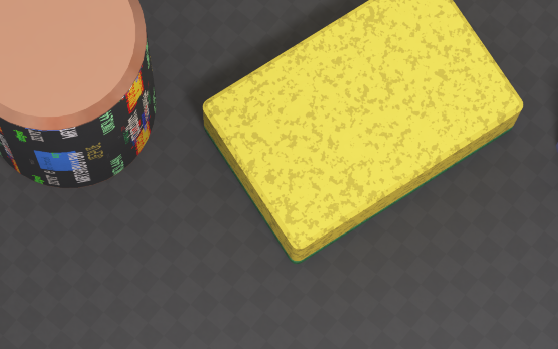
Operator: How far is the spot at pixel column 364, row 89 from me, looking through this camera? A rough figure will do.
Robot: 90 cm.
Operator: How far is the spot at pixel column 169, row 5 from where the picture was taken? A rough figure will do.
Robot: 94 cm.
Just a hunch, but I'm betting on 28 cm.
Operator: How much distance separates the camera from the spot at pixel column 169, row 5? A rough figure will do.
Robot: 94 cm.
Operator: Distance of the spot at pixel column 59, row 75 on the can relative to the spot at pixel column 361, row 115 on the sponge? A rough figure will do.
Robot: 14 cm.
